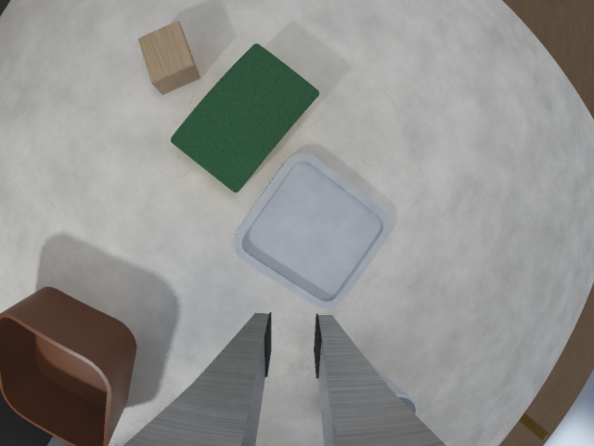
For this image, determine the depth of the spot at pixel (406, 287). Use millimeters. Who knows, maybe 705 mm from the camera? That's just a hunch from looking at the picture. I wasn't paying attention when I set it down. 322 mm
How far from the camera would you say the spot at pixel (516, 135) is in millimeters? 327 mm
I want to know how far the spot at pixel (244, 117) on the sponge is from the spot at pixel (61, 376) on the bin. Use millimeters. 382 mm
